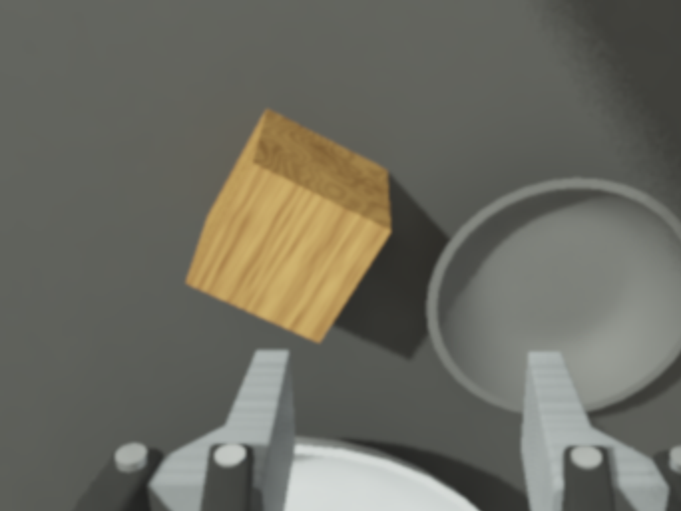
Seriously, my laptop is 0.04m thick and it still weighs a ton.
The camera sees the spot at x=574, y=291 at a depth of 0.3m.
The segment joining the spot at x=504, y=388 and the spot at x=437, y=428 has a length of 0.04m.
